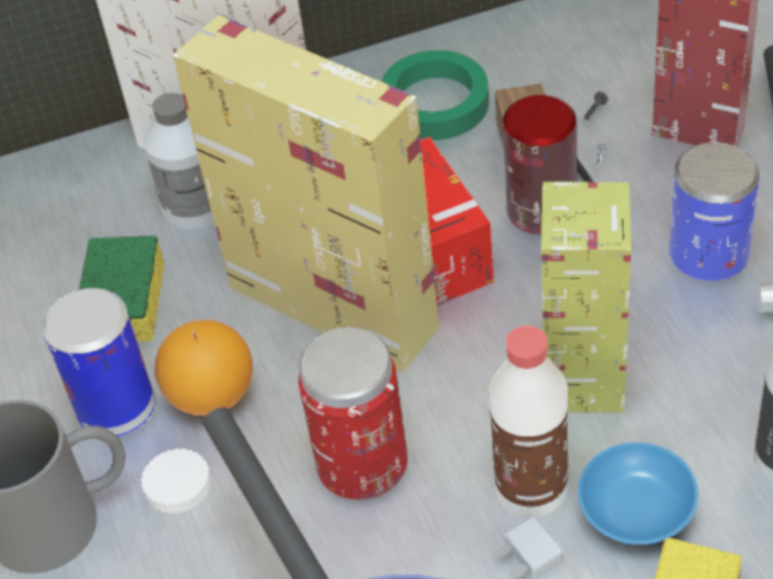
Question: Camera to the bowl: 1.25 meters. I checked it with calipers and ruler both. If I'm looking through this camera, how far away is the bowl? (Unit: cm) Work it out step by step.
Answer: Distance from the camera = 125.0 cm (your figure)
There's nothing to calculate: the depth is 125.0 cm.
